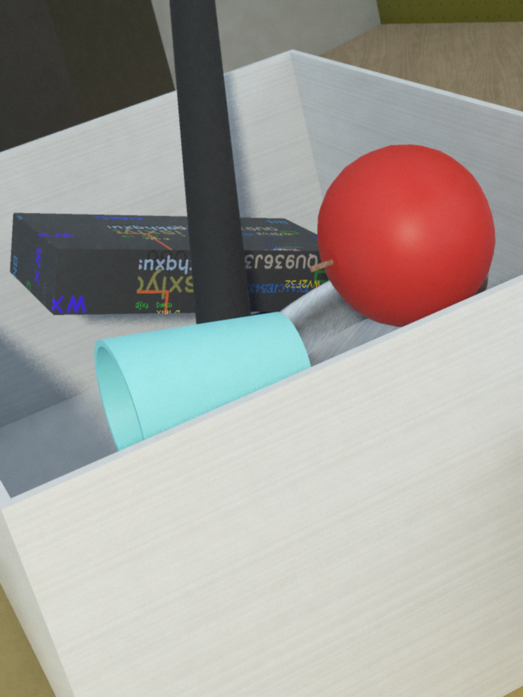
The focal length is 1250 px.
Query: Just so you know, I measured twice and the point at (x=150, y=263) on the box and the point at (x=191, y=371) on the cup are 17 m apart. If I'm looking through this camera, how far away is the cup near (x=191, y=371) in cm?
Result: about 49.8 centimetres
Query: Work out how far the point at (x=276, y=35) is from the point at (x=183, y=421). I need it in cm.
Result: about 409.9 centimetres
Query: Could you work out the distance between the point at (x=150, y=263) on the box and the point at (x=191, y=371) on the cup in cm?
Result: I think there's been a mix-up: it looks like 17 centimetres, not 17 m.
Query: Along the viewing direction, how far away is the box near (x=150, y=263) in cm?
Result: about 65.7 centimetres
